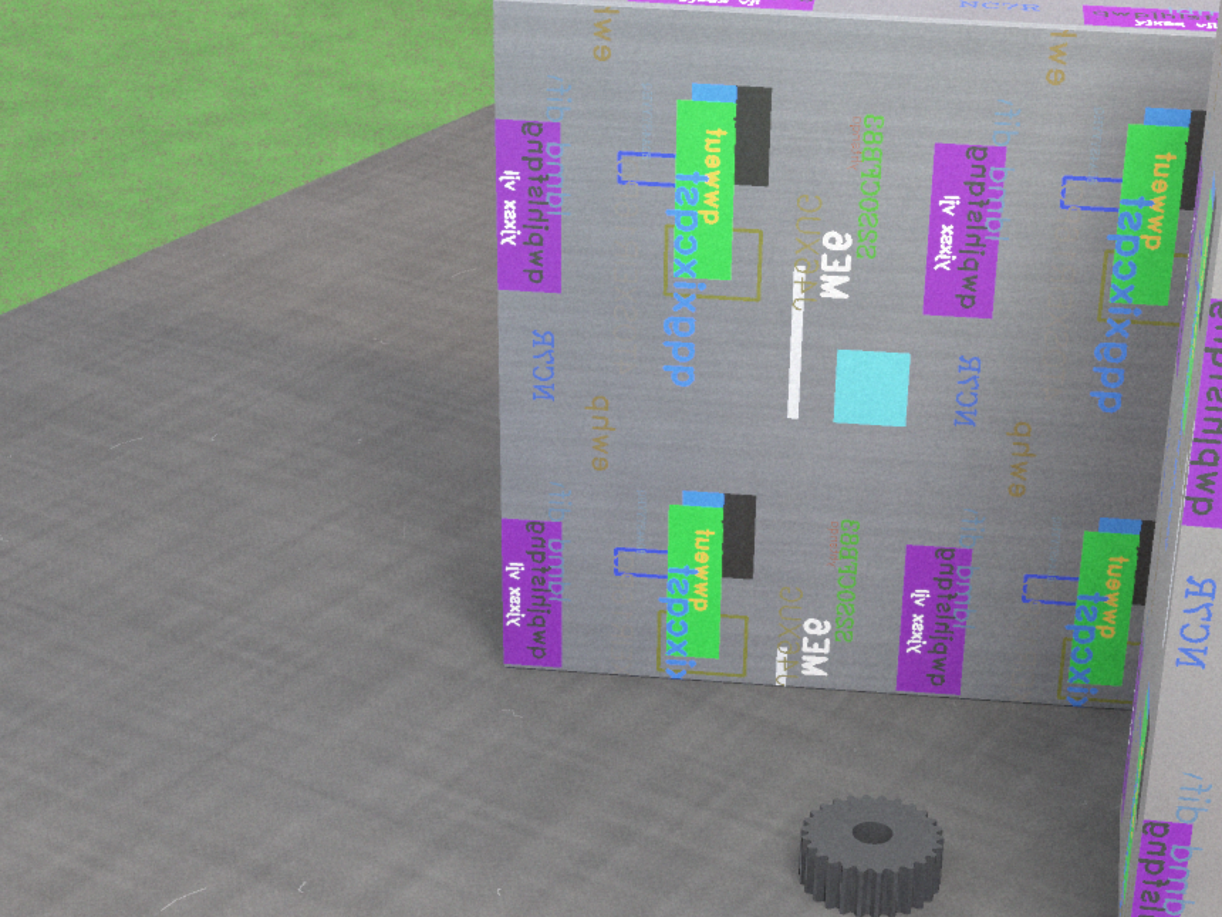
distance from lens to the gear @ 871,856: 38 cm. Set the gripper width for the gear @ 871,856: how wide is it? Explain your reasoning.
Distance from the camera ≈ 38.0 cm (given)
Edge pixels: (800, 851), (940, 863)
Size in pixels = √((940 − 800)² + (863 − 851)²) = 141 px
Focal length ≈ 2610 px
Real size = distance from the camera × size in pixels ÷ focal length = 38.0 × 141 ÷ 2610 = 2.1 cm
